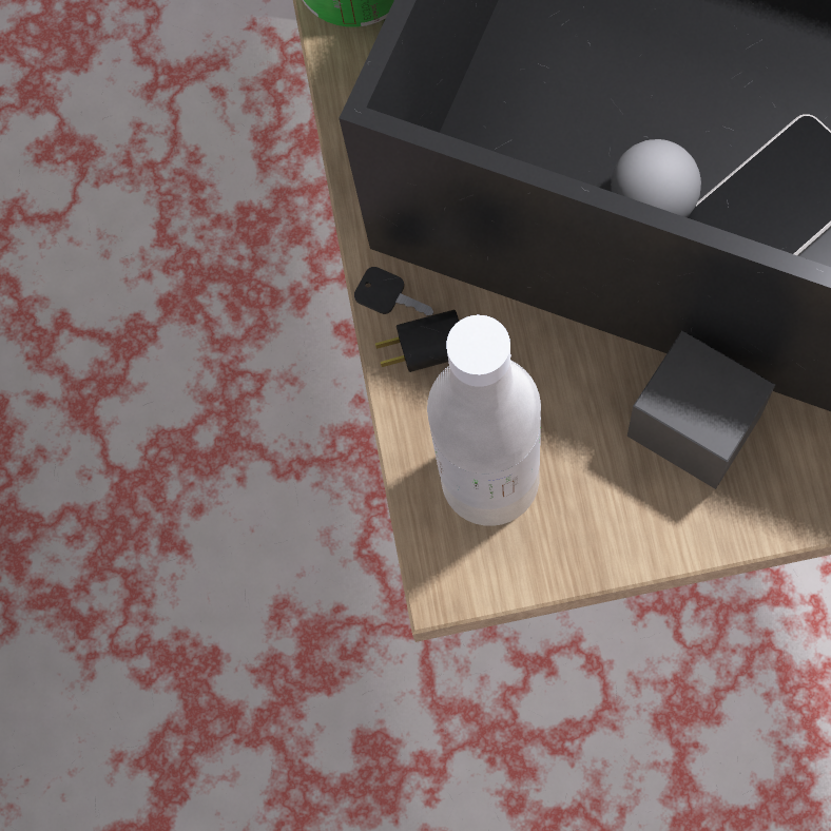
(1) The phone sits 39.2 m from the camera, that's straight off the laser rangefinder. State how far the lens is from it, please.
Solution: It looks closer to 39.2 in, so I'd double-check that 39.2 m.
